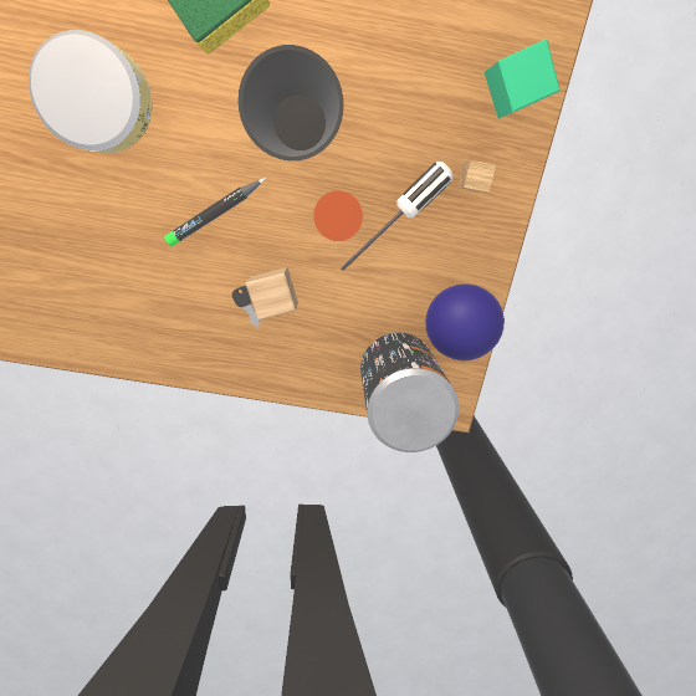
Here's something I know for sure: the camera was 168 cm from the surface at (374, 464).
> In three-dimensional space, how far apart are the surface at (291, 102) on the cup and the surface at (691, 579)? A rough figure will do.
226 cm.
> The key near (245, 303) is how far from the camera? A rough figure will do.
64 cm.
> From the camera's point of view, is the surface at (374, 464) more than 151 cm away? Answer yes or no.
Yes.
